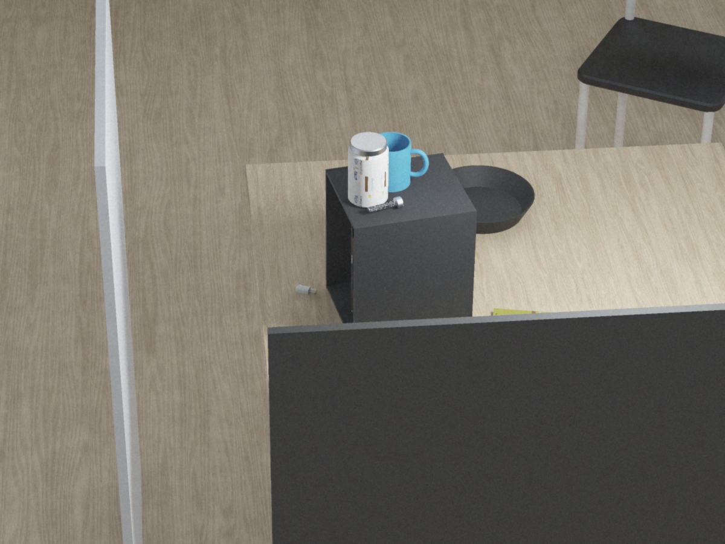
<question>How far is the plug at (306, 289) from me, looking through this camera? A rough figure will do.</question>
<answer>4.4 m.</answer>
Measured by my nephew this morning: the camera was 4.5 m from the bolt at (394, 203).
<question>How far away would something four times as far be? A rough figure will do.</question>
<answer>18 m.</answer>
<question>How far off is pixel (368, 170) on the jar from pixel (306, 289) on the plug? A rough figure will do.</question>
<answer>0.4 m.</answer>
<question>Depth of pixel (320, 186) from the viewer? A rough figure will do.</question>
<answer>5.2 m.</answer>
